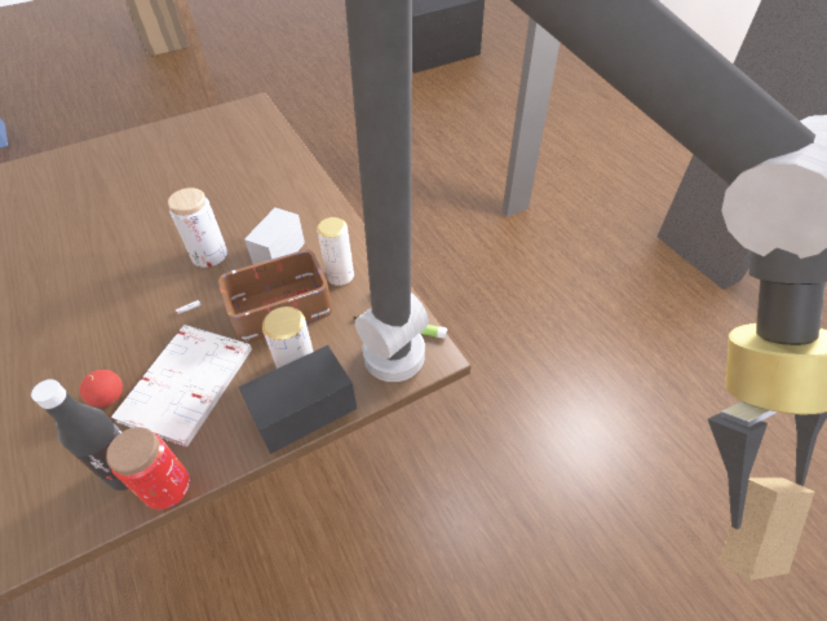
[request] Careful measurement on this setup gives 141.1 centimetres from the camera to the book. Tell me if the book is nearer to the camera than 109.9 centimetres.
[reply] no
